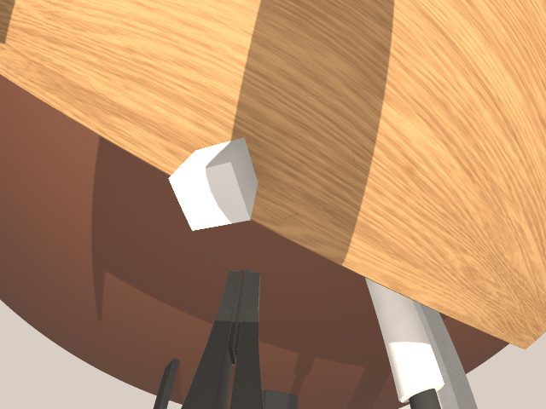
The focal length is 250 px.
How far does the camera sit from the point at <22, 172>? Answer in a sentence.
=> The point at <22, 172> sits about 102.8 cm away.
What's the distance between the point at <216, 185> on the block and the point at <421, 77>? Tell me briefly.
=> About 11.7 cm, straight-line.
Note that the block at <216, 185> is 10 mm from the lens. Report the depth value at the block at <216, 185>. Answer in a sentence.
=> About 10 cm, going by the photo. Is 10 mm a typo?
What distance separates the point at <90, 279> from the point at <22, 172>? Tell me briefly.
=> Somewhere around 90.2 cm.
